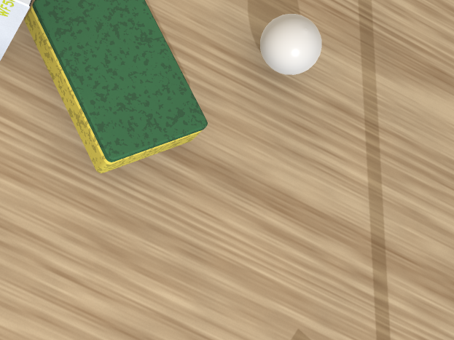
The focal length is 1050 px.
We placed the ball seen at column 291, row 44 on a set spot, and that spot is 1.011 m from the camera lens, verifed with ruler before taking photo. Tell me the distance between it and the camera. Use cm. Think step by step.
Depth = 101.1 cm (given)
So the depth is 101.1 cm.
